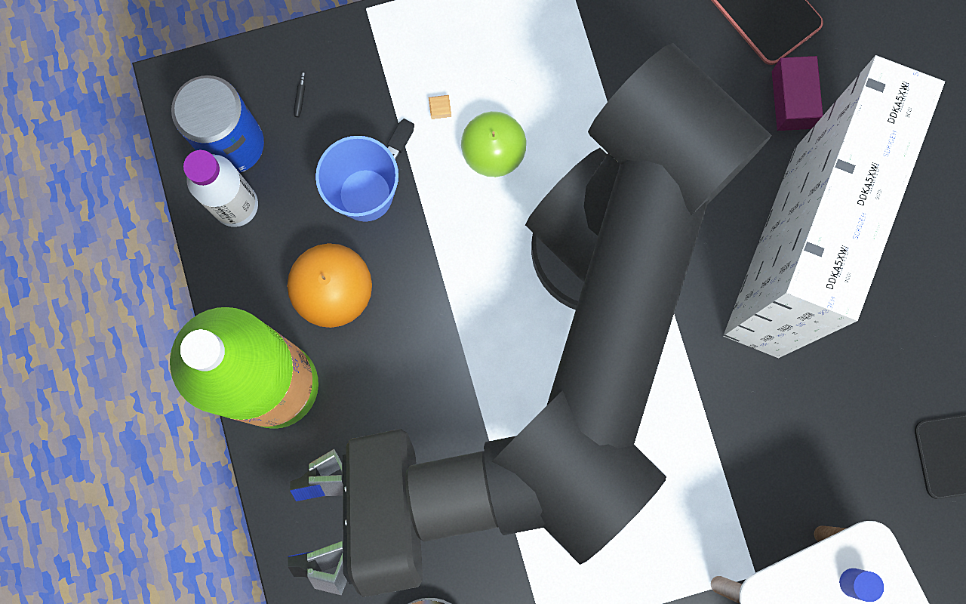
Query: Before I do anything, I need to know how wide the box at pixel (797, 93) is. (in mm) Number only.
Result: 45
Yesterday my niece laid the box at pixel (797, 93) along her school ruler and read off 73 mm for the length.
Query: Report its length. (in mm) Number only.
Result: 73
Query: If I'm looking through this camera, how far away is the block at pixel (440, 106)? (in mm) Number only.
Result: 1257
